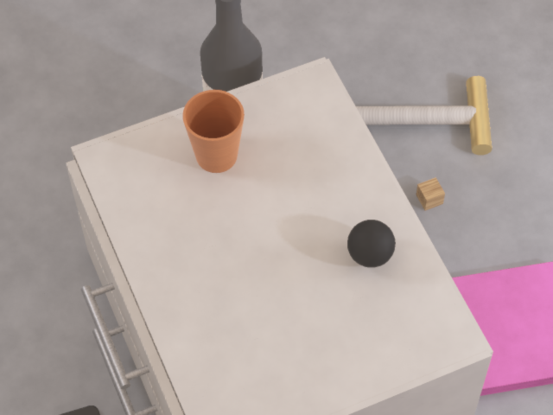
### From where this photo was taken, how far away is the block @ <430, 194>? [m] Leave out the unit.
1.8

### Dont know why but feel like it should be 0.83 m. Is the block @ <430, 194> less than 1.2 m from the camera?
No

